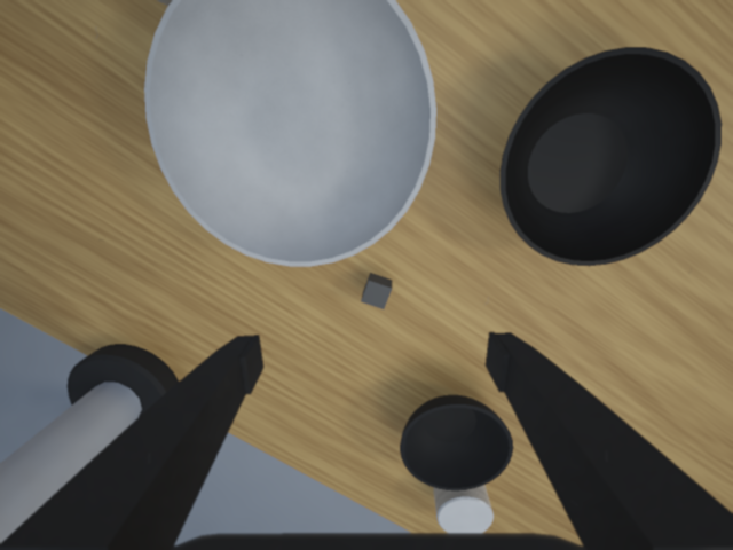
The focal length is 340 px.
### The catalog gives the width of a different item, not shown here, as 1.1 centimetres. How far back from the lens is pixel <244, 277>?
27 centimetres

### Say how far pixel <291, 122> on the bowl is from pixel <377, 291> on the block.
13 centimetres

